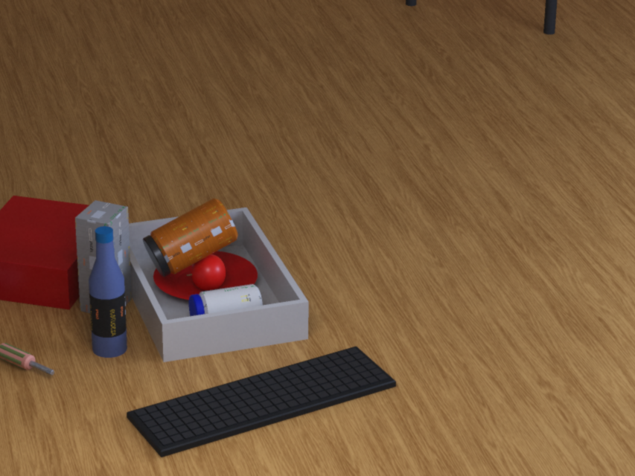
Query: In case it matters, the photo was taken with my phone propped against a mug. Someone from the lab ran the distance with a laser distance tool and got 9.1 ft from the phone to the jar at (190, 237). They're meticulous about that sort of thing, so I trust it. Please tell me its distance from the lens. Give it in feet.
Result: 9.1 ft
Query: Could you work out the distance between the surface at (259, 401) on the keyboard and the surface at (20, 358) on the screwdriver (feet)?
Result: 1.2 ft
